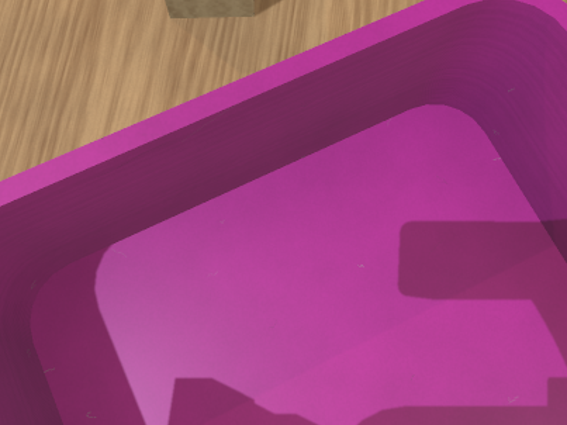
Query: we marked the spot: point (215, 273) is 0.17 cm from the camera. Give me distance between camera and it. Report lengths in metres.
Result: It looks closer to 0.172 m, so I'd double-check that 0.17 cm.
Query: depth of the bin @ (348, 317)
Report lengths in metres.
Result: 0.169 m
